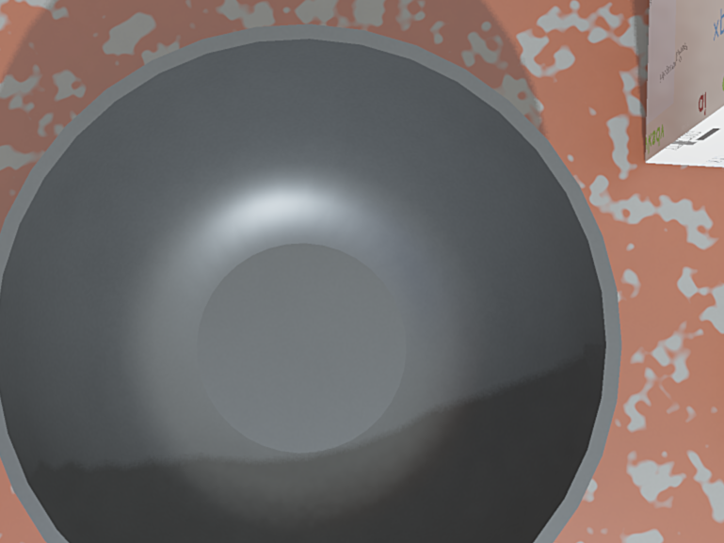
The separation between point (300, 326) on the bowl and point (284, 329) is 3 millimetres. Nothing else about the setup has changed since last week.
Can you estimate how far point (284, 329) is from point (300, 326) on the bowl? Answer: 3 millimetres
